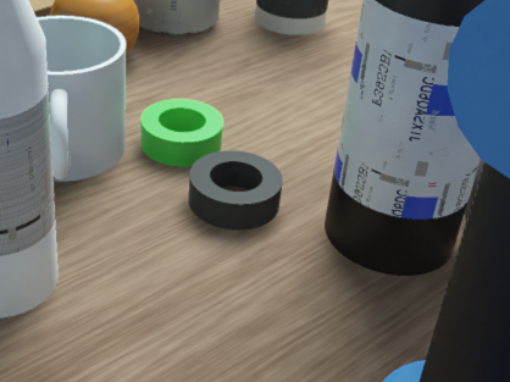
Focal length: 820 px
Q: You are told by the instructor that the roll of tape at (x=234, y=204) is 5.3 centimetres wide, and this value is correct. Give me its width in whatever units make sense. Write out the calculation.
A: Real size = 5.3 cm (from the question)
So the width is 5.3 cm.
